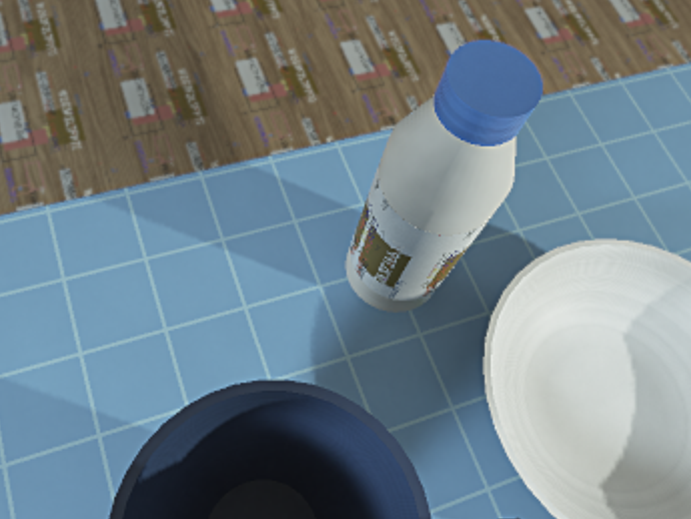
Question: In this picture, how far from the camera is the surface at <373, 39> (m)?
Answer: The depth is 1.242m.

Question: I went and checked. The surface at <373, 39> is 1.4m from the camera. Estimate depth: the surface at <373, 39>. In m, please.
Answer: It's 1.4m.

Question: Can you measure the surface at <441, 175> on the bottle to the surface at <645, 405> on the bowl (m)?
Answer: 0.193m

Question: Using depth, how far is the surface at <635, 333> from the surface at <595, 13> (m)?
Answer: Straight line: 1.486m.

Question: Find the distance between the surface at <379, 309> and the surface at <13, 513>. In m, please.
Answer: 0.207m

